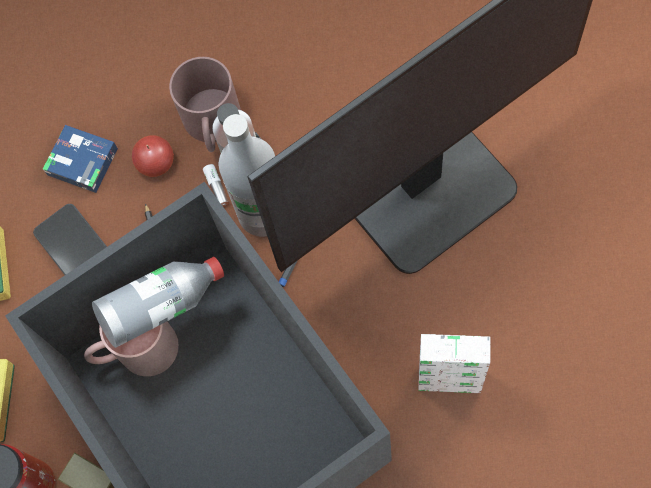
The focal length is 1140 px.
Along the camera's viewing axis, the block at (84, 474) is 1.52 m out.
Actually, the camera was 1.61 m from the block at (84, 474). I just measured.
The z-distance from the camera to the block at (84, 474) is 1.61 m.
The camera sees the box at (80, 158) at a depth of 1.81 m.
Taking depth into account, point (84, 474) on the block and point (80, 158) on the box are 0.5 m apart.
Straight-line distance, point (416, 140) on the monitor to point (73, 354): 0.62 m.
